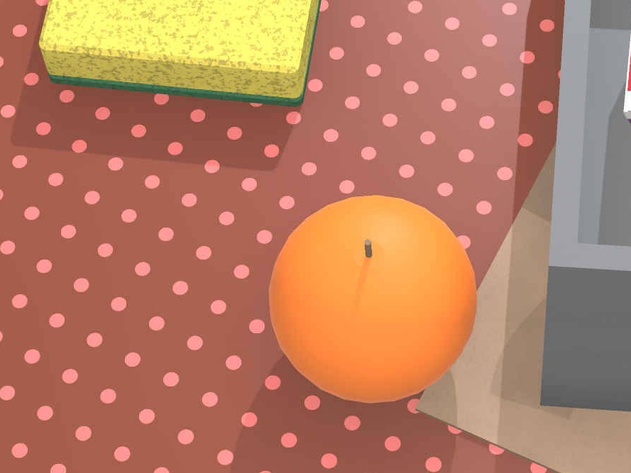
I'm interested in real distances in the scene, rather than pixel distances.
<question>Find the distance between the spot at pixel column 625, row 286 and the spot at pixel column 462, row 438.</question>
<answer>about 12.4 centimetres</answer>
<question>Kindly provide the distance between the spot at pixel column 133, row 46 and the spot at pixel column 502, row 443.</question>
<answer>about 22.5 centimetres</answer>
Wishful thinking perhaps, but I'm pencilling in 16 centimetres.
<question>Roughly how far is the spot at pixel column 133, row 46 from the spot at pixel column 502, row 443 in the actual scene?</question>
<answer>about 22.5 centimetres</answer>
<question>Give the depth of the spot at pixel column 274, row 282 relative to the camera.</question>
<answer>about 85.7 centimetres</answer>
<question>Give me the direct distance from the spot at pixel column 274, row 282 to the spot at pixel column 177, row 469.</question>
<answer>about 8.6 centimetres</answer>
